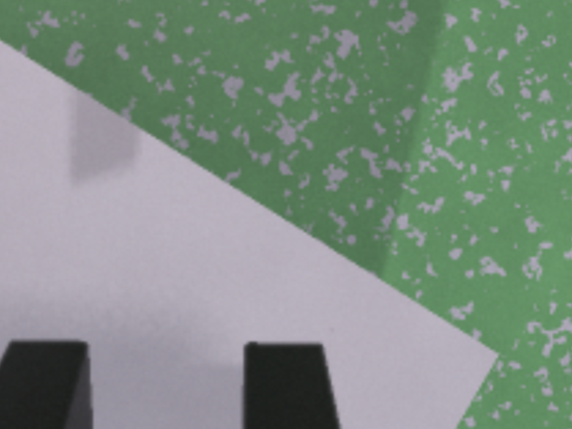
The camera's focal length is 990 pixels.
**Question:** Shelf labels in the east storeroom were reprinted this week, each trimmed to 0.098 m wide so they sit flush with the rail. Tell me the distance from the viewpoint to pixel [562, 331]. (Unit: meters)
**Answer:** 0.24 m

